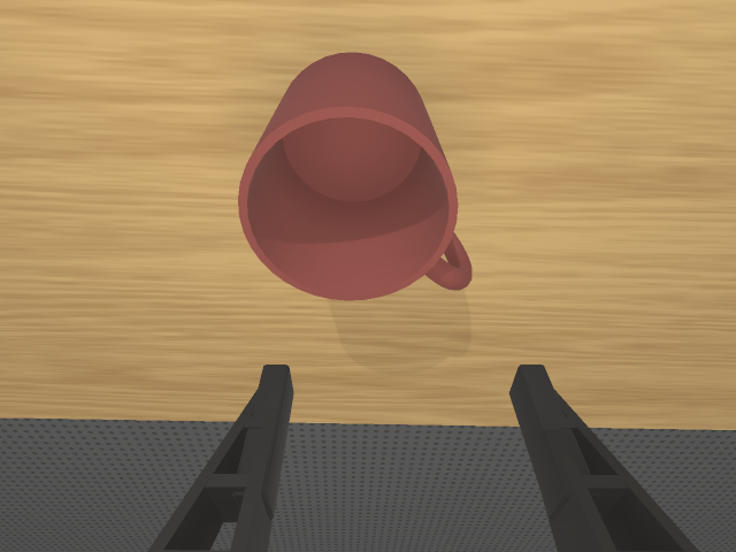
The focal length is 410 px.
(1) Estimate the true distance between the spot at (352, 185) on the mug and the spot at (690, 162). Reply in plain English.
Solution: Roughly 17.4 cm in a straight line.
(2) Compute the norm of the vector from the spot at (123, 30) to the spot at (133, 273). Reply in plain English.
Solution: Close to 13.6 cm.
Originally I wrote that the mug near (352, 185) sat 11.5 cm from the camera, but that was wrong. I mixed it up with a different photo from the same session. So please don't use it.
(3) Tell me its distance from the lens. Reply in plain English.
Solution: The camera is 21.6 cm from the mug near (352, 185).
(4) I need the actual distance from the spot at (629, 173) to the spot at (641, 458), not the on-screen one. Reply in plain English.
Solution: approx 252.8 cm
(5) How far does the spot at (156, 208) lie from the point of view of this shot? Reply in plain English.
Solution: Close to 22.7 cm.
